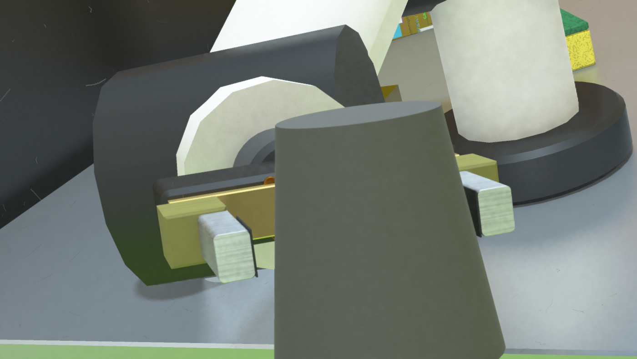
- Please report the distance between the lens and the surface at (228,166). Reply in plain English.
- About 56.3 cm from the camera.
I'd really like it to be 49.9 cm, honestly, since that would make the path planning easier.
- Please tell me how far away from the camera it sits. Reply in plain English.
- About 56.3 cm from the camera.
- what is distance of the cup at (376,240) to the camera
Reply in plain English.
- It's about 38 cm away.
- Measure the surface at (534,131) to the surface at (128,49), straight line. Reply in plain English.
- I get 53.7 cm.
